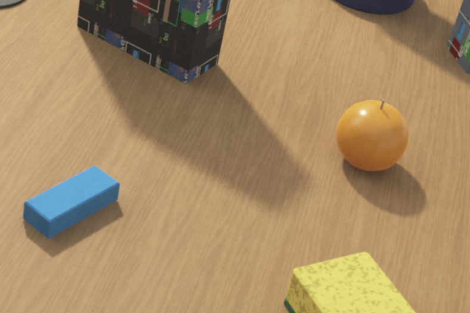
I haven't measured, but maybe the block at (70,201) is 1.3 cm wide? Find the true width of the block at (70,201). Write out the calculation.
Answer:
Distance from the camera ≈ 83.0 cm
Endpoints: (61, 183), (82, 219)
Size in pixels = √((82 − 61)² + (219 − 183)²) = 42 px
Focal length ≈ 990 px
True size = distance from the camera × size in pixels ÷ focal length = 83.0 × 42 ÷ 990 = 3.5 cm
